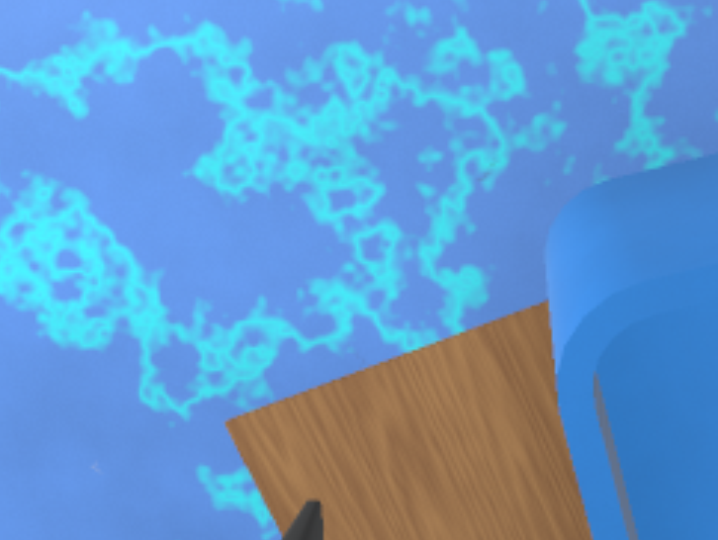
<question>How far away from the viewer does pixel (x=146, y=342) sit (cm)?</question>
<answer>30.5</answer>
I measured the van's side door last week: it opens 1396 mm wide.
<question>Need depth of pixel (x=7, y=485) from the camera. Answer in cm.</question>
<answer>32.8</answer>
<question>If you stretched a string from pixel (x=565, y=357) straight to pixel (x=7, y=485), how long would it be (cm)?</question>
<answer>20.3</answer>
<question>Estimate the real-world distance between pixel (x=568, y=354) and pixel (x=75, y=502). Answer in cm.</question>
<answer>19</answer>
